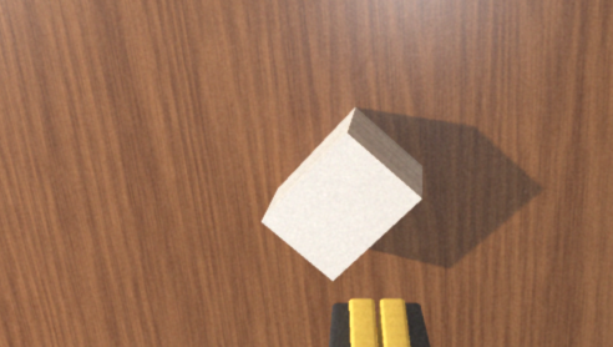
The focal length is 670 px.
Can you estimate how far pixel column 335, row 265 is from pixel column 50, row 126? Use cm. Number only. 9.6
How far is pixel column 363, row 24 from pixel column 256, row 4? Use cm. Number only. 2.9
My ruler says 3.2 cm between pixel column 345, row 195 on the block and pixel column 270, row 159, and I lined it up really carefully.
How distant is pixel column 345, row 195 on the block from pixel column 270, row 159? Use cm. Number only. 3.2
